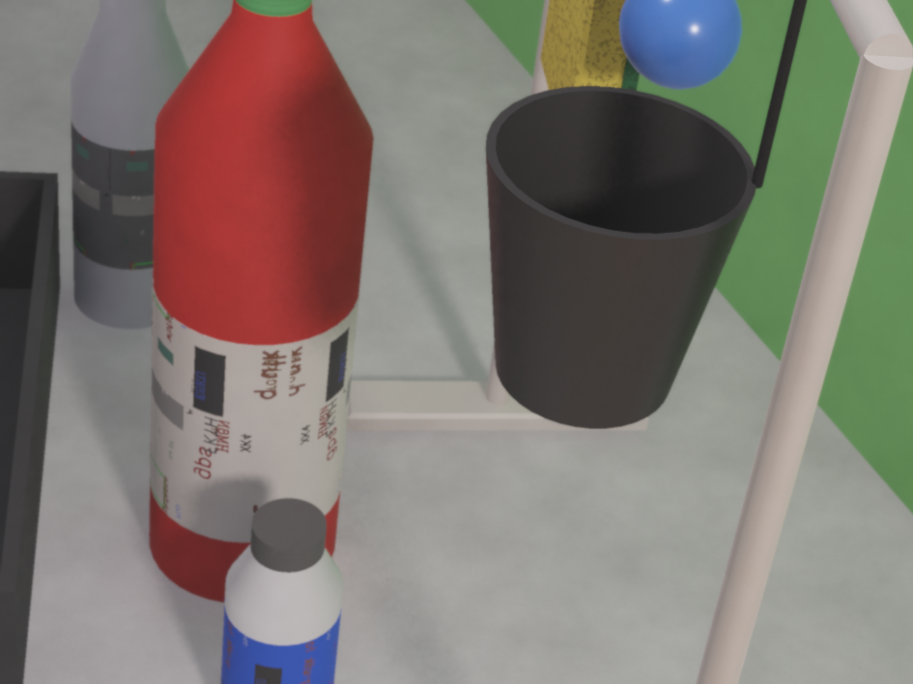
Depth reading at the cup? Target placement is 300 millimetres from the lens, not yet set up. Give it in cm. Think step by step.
Real span ≈ 10.6 cm
Edges: (617, 88), (631, 423)
Span in the image = √((631 - 617)² + (423 - 88)²) = 335 px
Focal length ≈ 1940 px
Depth = focal length · real span / span in the image = 1940 · 10.6 / 335 = 61.4 cm
